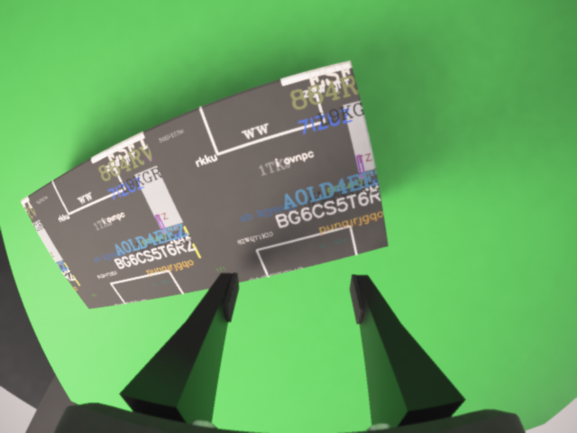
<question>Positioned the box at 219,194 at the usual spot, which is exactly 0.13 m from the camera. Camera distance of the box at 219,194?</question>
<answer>The camera is 0.13 m from the box at 219,194.</answer>
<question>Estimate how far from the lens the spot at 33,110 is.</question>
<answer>0.153 m from the camera.</answer>
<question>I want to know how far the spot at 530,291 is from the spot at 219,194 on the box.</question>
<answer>I get 0.317 m.</answer>
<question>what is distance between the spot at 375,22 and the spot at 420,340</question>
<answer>Straight line: 0.273 m.</answer>
